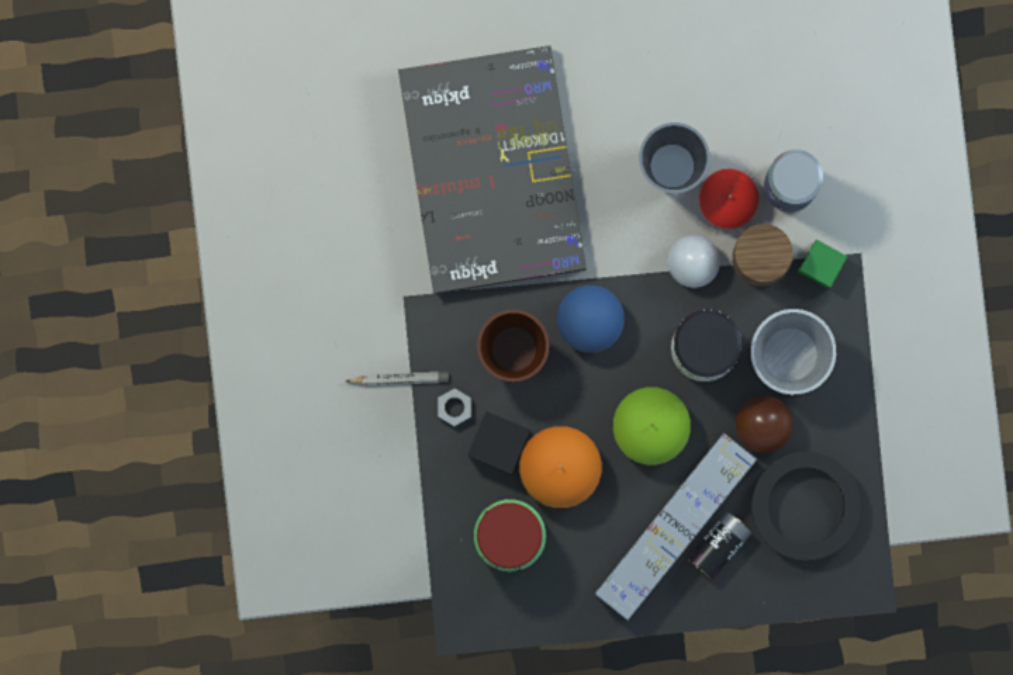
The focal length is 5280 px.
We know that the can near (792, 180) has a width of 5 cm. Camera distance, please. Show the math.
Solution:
Physical span ≈ 5.0 cm (from the question)
Endpoints: (771, 166), (814, 195)
Span in the image = √((814 - 771)² + (195 - 166)²) = 52 px
Distance from the camera = focal length × physical span / span in the image = 5280 × 5.0 / 52 = 507.7 cm
